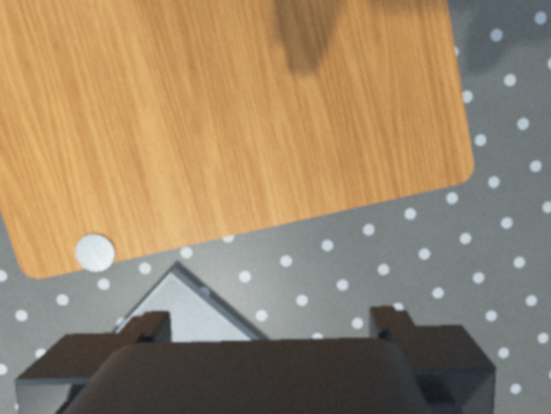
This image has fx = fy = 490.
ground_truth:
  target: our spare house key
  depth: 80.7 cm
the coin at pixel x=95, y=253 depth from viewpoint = 32.3 cm
